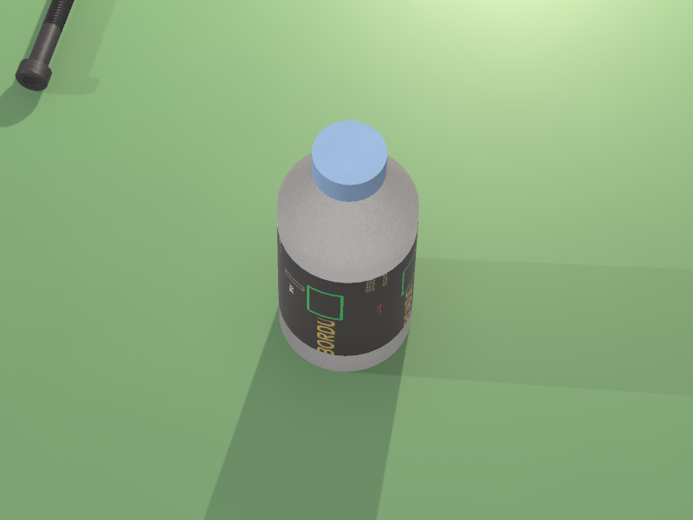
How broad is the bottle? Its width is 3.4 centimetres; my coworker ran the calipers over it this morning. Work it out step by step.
True span = 3.4 cm (from the question)
There's nothing to calculate: the width is 3.4 cm.
